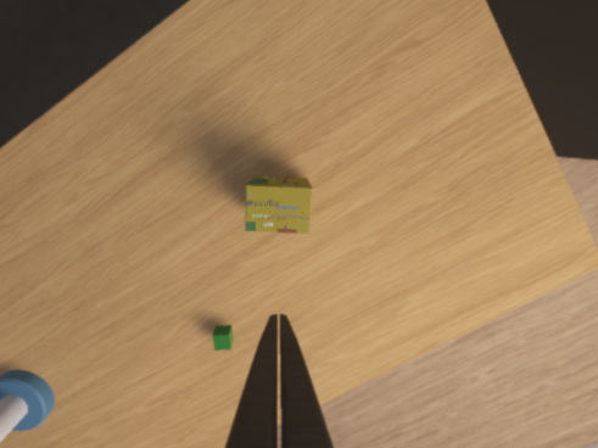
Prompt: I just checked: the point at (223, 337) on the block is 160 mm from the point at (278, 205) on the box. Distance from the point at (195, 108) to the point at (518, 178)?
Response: 298 mm

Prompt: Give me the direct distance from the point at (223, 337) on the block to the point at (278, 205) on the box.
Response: 160 mm

